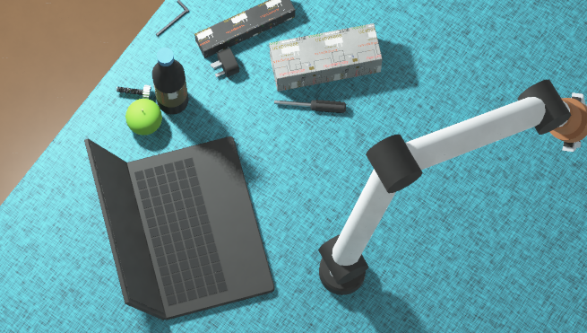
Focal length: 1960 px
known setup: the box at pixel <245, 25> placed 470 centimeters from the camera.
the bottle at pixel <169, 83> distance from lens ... 450 centimeters.
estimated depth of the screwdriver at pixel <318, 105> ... 466 centimeters.
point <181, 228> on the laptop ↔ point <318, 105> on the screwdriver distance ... 44 centimeters.
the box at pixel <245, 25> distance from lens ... 470 centimeters.
